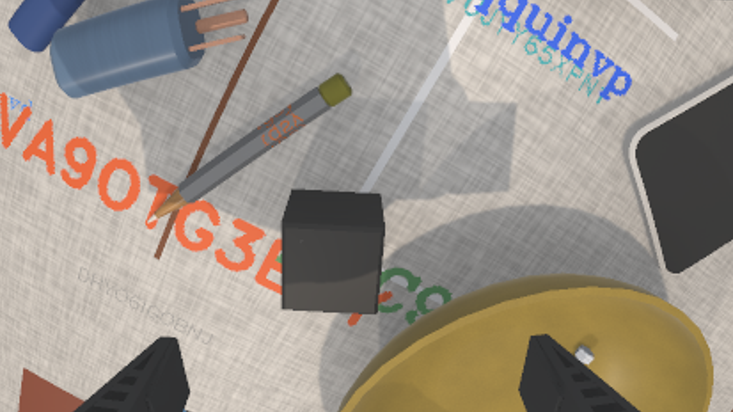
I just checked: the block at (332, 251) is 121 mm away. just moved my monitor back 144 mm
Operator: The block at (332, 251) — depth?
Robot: That's given as 121 mm.
